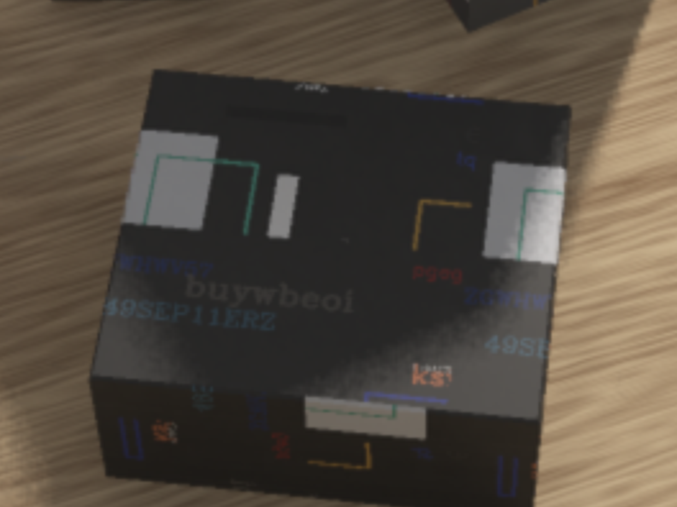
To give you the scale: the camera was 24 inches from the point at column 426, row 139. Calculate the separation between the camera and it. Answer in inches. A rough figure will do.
24 inches
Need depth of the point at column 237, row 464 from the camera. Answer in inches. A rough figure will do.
About 24 inches
